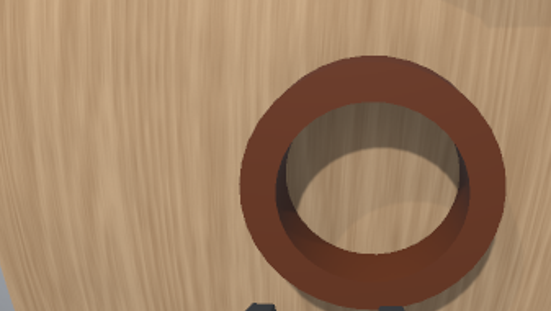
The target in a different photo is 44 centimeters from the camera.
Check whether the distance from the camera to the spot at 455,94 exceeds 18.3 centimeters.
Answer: no
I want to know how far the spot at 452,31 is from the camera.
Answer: I'd say 17.3 centimeters.
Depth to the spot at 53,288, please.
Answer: Maybe 25.8 centimeters.
